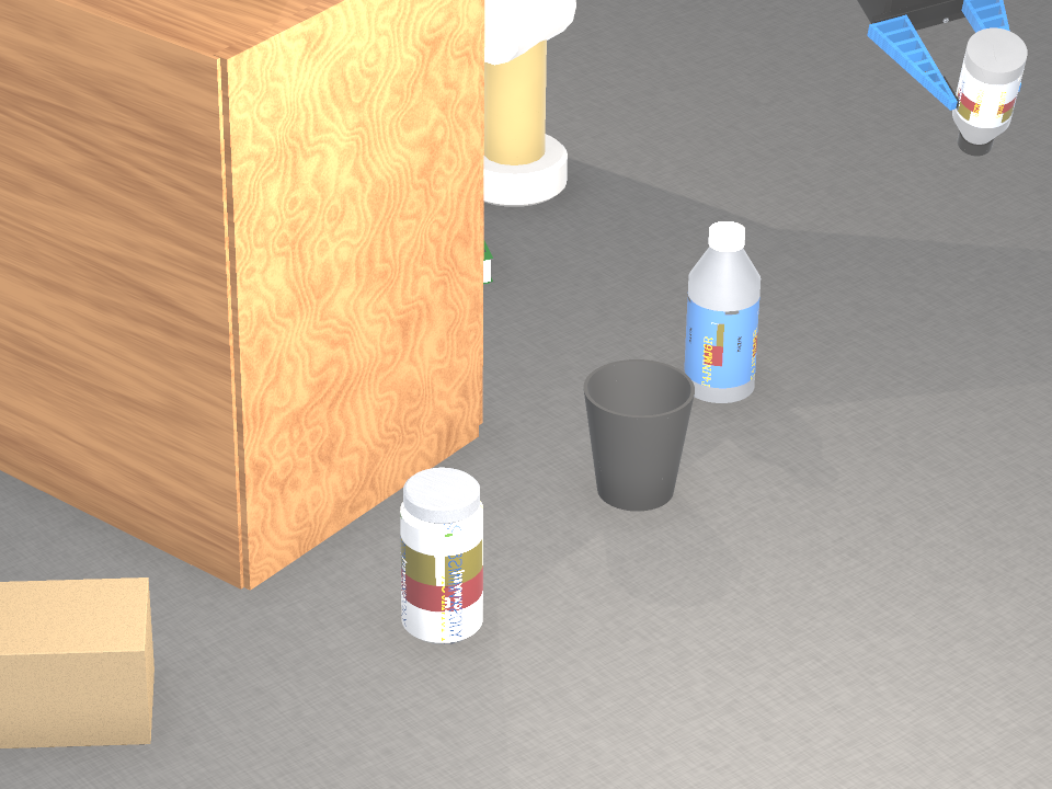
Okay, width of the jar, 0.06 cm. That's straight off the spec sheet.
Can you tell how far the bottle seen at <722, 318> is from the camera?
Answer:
The bottle seen at <722, 318> sits about 2.55 m away.
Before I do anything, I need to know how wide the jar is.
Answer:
That 0.06 cm doesn't fit this picture. I'd estimate 0.06 m.
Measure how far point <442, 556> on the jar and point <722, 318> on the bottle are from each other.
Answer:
~0.42 m
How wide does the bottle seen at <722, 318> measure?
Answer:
Somewhere near 0.06 m.
